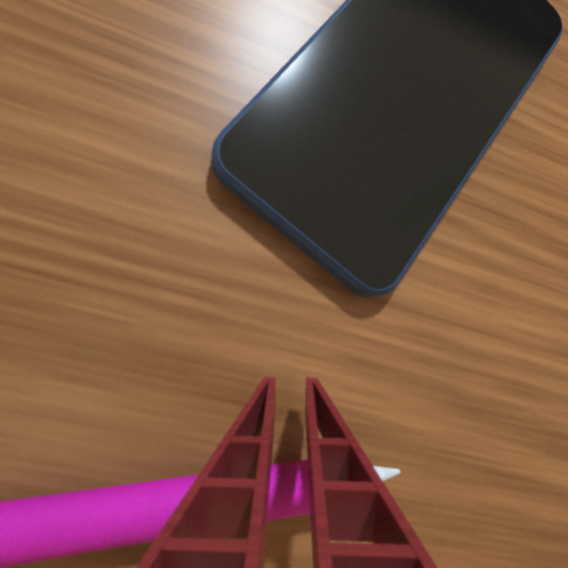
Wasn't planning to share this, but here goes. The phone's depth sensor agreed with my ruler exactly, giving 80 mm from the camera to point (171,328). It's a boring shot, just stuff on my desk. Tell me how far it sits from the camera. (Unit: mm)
80 mm.

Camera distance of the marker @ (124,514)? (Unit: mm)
Depth: 64 mm.

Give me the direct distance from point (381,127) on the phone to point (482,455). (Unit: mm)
It comes to 96 mm.

